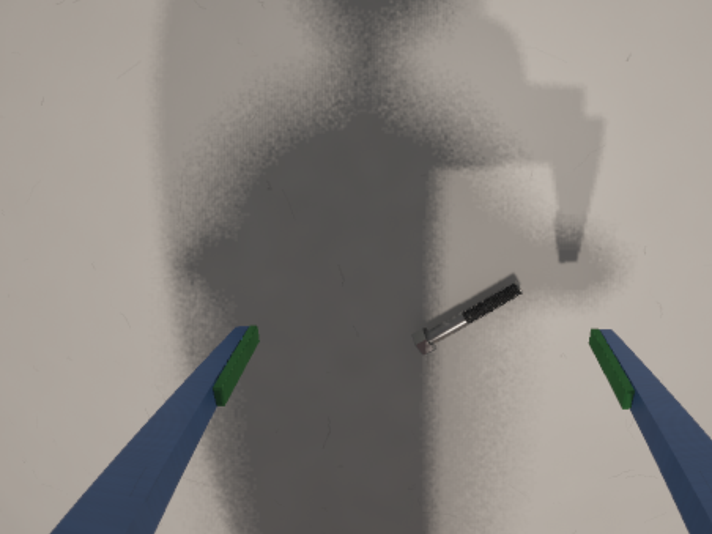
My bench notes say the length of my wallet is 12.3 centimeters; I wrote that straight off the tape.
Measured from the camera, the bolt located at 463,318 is 17.4 centimeters away.
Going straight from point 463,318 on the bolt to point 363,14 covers 9.7 centimeters.
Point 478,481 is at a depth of 20.5 centimeters.
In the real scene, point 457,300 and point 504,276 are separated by 1.7 centimeters, point to point.
